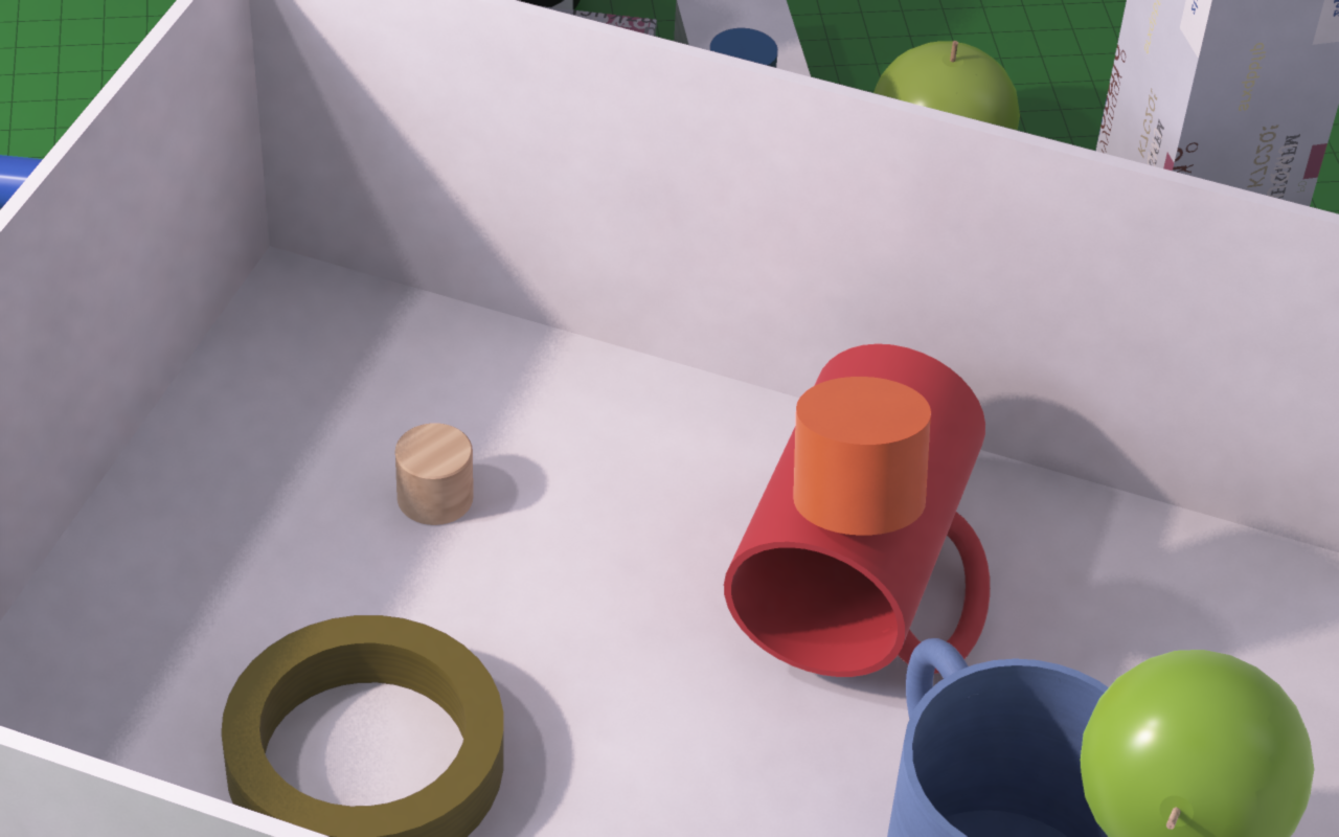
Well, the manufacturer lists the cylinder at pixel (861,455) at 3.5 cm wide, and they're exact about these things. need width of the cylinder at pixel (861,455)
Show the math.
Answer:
Real size = 3.5 cm (given)
So the width is 3.5 cm.
